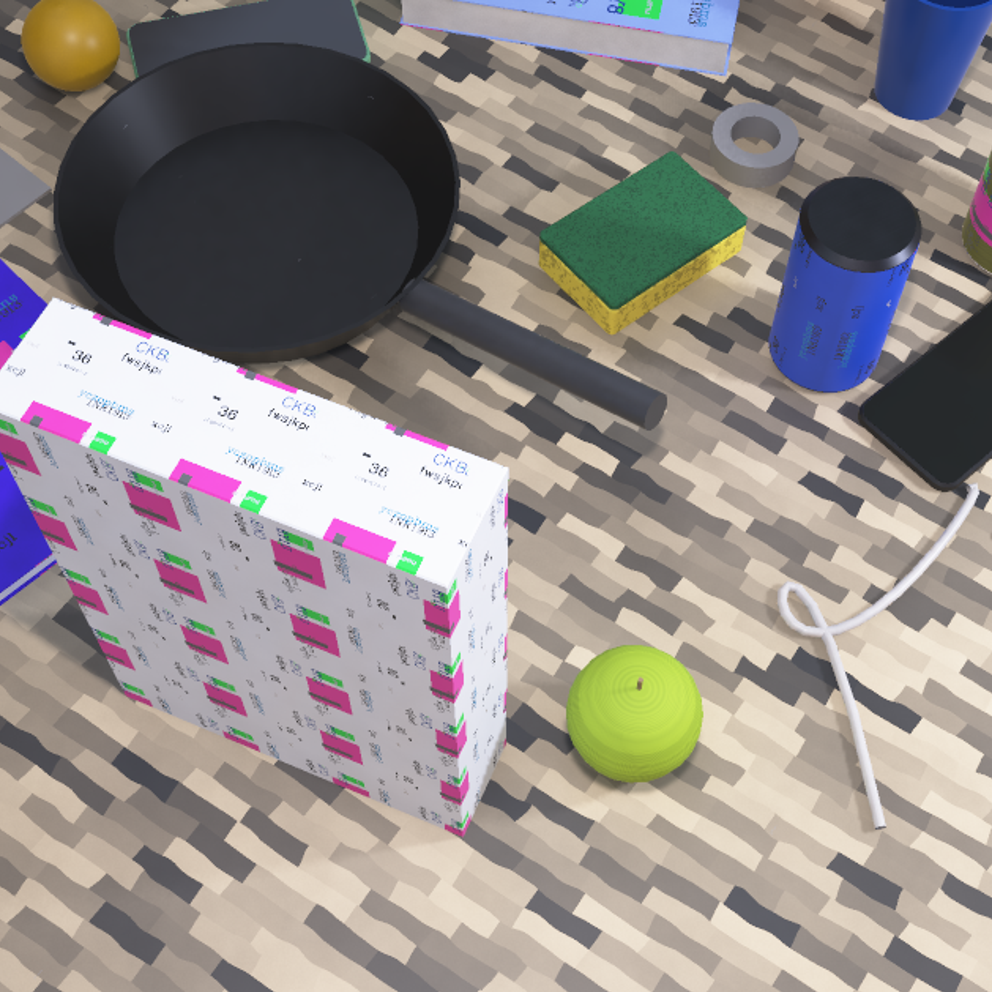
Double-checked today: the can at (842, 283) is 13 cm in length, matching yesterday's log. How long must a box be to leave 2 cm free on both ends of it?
It works out to 17 cm.
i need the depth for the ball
The depth is 99.5 cm.
